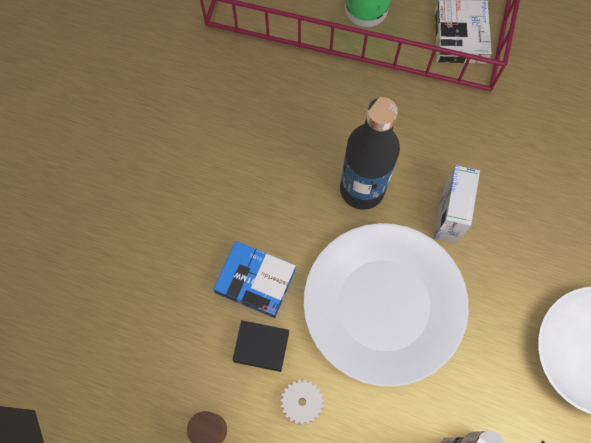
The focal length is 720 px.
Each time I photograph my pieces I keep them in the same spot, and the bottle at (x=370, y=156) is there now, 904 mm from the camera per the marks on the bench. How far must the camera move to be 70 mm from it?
834 mm
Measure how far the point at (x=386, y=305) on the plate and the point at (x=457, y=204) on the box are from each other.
178 mm
